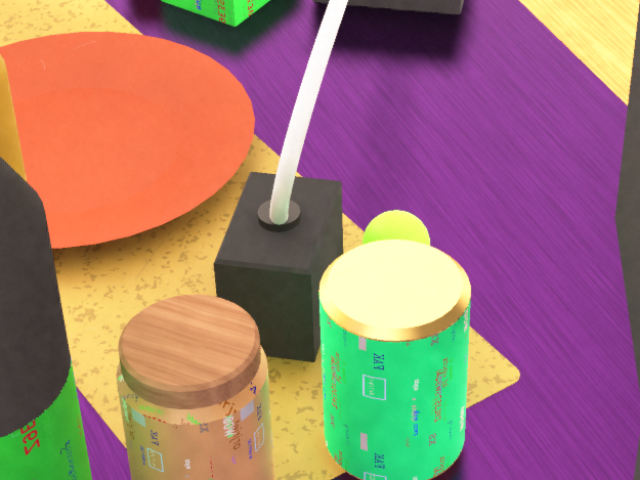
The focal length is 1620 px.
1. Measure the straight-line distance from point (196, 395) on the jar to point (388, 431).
0.125 m.
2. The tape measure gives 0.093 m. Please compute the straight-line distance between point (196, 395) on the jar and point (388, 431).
0.093 m.
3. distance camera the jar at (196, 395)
0.533 m.
